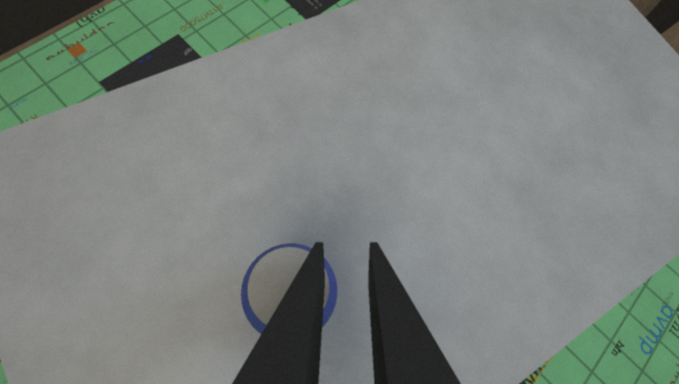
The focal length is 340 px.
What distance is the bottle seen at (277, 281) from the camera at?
around 12.7 cm
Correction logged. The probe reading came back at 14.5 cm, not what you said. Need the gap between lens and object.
14.5 cm
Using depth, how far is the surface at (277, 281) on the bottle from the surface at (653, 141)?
around 43.7 cm
